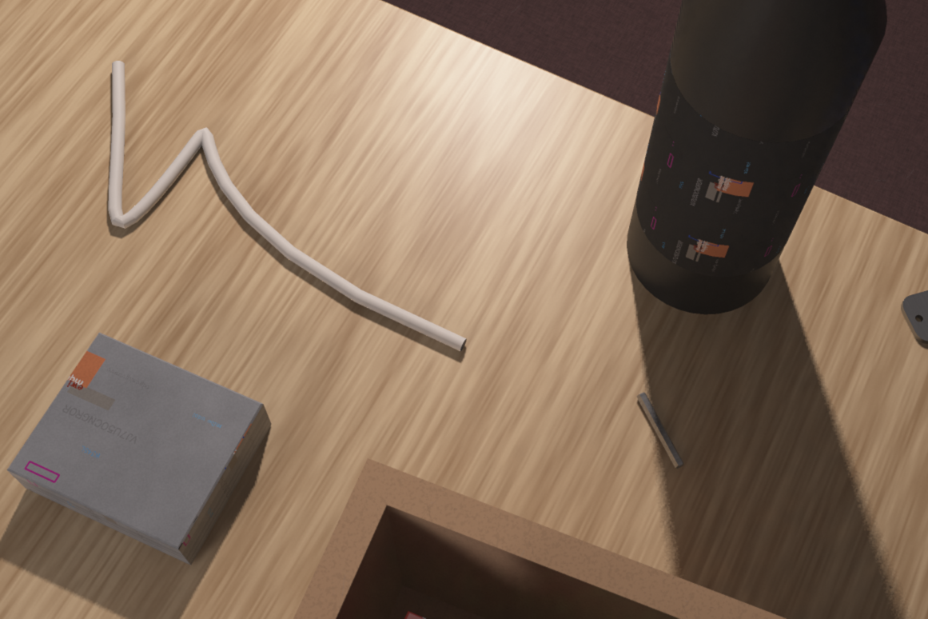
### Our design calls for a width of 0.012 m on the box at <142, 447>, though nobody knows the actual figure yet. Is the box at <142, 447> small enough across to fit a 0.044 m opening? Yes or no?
no

